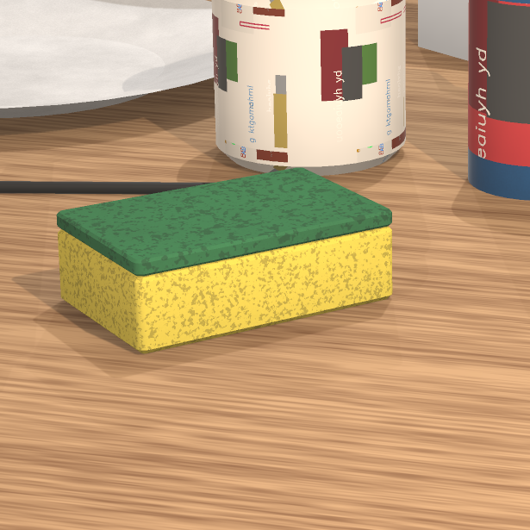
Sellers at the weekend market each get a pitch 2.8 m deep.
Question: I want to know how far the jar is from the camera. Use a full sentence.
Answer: The depth of the jar is 0.928 m.

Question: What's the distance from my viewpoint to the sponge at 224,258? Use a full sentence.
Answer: The distance between the lens and the sponge at 224,258 is 0.755 m.

